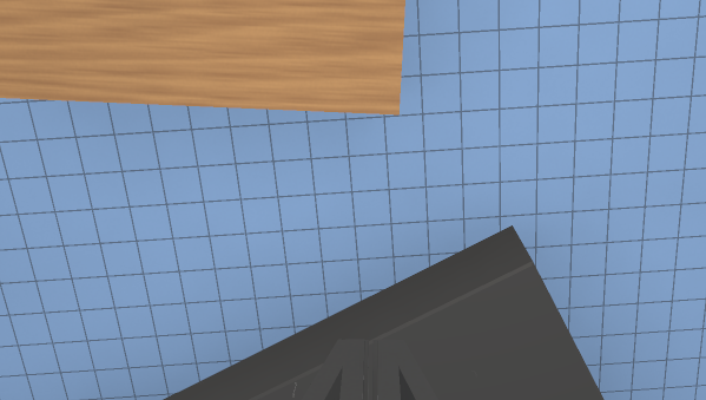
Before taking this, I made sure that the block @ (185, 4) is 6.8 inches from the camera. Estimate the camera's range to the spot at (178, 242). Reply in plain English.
The camera is 9.3 inches from the spot at (178, 242).
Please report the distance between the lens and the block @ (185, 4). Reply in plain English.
6.8 inches from the camera.
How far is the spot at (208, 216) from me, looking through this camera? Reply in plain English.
9.1 inches from the camera.
